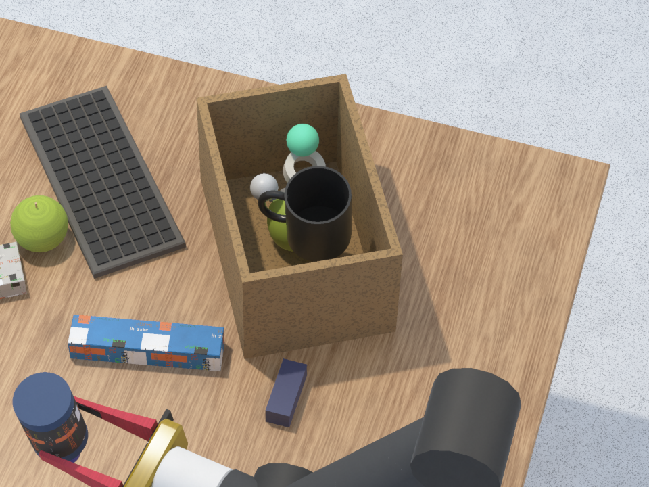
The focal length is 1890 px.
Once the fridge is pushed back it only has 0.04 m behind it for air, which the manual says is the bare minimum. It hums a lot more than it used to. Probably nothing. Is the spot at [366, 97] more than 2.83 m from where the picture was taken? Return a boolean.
true

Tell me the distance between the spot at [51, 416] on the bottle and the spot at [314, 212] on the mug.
about 0.58 m

